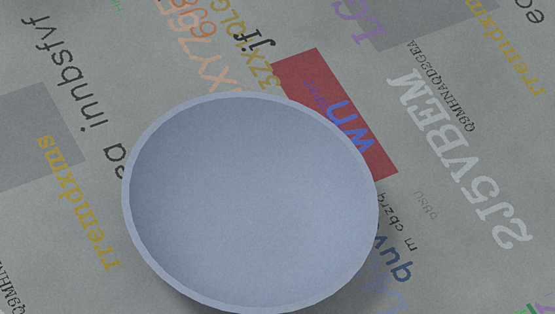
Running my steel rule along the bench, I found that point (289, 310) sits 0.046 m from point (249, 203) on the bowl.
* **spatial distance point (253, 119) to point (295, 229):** 0.035 m.
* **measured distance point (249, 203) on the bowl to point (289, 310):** 0.046 m.
